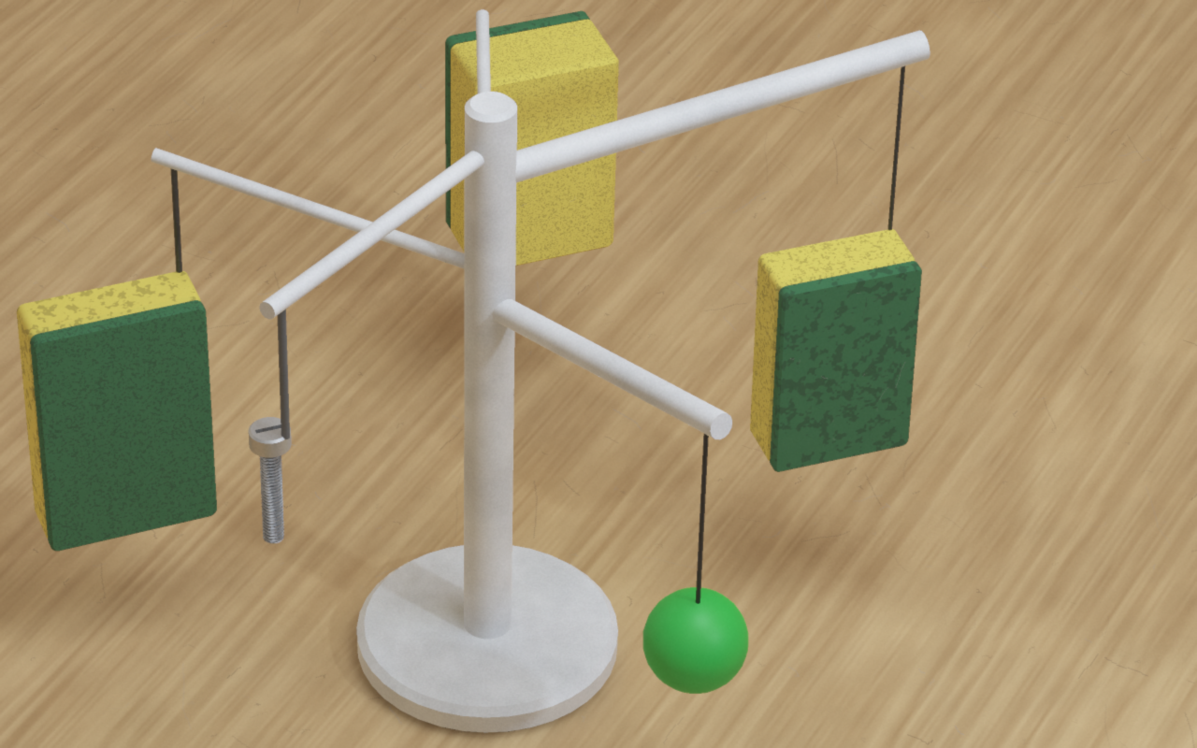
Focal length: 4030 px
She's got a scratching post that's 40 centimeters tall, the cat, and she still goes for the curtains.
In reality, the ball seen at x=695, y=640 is 4 centimeters wide.
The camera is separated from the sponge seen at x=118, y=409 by 157 centimeters.
